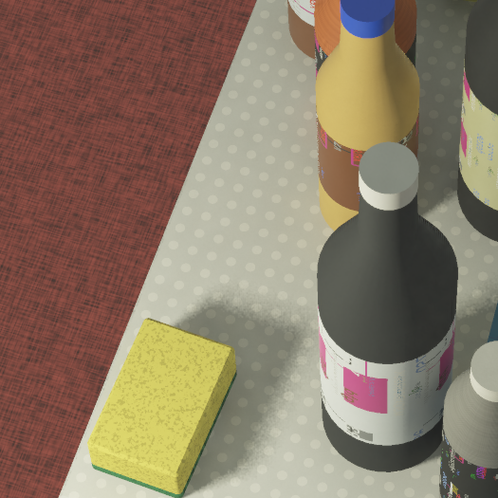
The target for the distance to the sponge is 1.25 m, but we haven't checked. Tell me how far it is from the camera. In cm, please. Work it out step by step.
True size ≈ 9.5 cm
Edge pixels: (129, 481), (195, 334)
Size in the image = √((195 - 129)² + (481 - 334)²) = 161 px
Focal length ≈ 2870 px
Depth = focal length · true size / size in the image = 2870 · 9.5 / 161 = 169.3 cm
